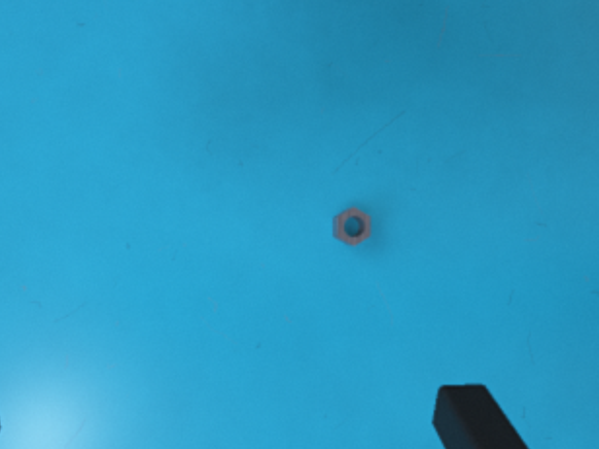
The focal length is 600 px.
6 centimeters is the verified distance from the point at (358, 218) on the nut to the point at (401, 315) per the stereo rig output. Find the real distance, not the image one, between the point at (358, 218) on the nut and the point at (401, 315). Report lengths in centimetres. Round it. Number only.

6

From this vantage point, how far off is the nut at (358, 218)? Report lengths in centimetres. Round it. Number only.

33

